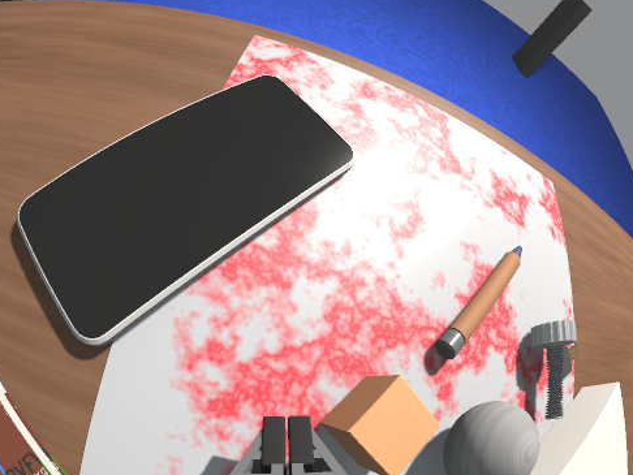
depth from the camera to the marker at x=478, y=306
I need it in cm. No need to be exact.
15 cm
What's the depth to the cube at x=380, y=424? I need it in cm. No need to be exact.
9 cm
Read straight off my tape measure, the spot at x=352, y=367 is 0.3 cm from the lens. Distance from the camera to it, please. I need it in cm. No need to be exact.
0.3 cm can't be right. It looks like about 12 cm.
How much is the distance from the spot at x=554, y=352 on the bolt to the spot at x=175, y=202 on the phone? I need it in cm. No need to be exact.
21 cm
